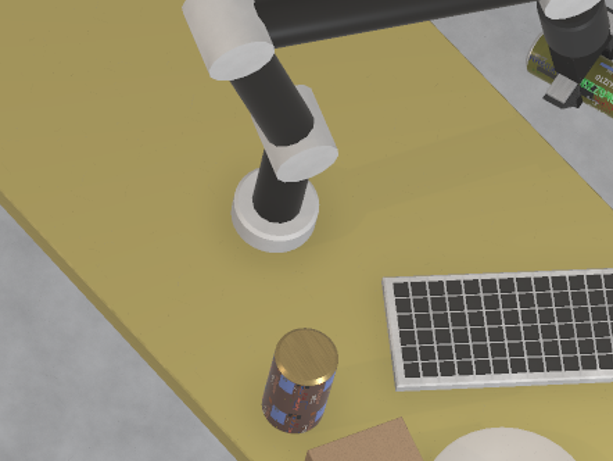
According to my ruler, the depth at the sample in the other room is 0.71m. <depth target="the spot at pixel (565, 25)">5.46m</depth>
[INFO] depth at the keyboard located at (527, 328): 5.6m
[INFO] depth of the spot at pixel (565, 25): 5.46m
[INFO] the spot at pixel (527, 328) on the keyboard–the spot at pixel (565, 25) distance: 0.35m
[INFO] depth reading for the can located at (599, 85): 5.61m
